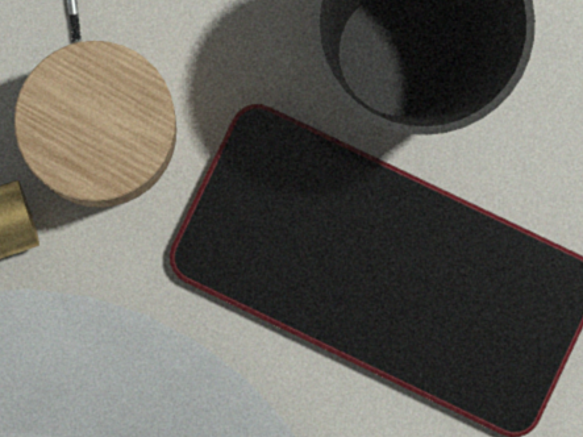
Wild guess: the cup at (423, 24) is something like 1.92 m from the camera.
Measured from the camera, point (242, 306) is 0.98 m away.
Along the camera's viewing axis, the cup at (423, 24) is 0.99 m out.
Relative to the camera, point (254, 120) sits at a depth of 0.99 m.
